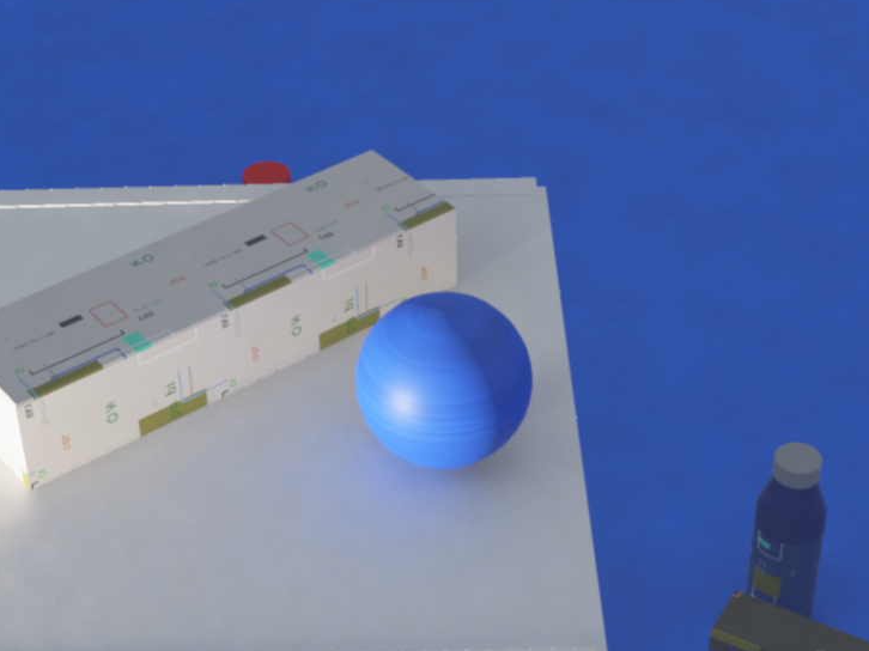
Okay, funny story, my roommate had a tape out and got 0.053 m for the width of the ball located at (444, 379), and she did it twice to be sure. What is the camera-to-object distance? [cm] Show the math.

Physical span = 5.3 cm (your figure)
Edges: (357, 380), (532, 380)
Span in pixels = 532 - 357 = 175 px
Focal length: about 1900 px
Depth = focal length * physical span / span in pixels = 1900 * 5.3 / 175 = 57.5 cm
